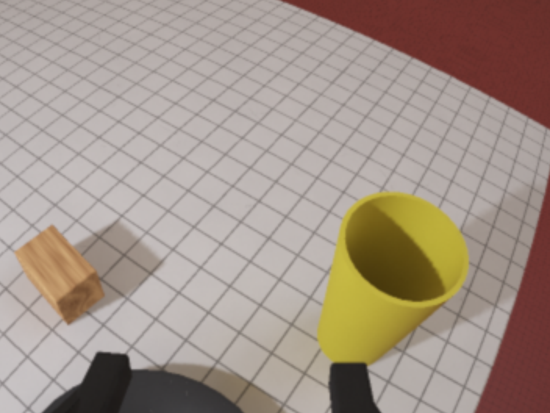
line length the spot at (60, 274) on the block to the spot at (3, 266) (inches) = 3
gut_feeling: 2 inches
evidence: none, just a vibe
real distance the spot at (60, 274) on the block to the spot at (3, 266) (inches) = 3
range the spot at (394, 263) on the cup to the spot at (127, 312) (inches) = 7
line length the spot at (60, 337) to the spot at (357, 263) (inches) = 8
